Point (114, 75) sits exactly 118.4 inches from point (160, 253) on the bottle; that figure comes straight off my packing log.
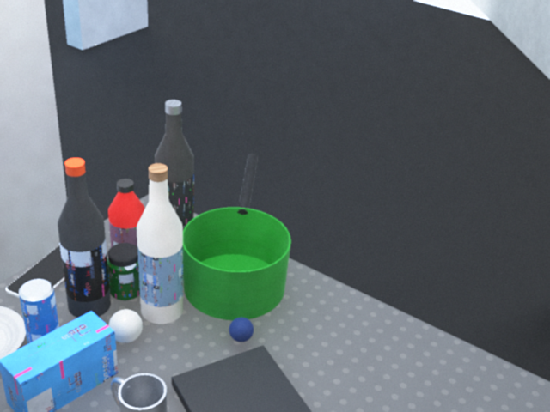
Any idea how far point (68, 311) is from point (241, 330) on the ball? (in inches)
12.6 inches.
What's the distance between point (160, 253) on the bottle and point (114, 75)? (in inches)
118.4 inches.
